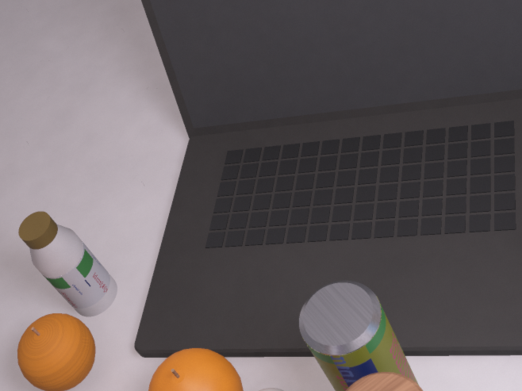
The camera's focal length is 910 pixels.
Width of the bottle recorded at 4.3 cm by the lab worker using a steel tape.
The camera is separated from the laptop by 84 cm.
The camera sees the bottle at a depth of 77.7 cm.
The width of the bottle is 4.3 cm.
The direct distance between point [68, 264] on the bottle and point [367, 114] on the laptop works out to 30.3 cm.
